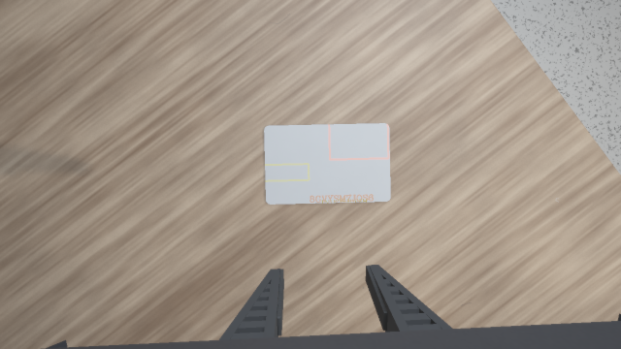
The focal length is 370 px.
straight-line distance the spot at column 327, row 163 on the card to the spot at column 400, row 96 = 0.068 metres.
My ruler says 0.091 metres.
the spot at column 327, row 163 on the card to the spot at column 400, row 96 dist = 0.091 metres.
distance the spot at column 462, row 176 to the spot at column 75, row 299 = 0.374 metres.
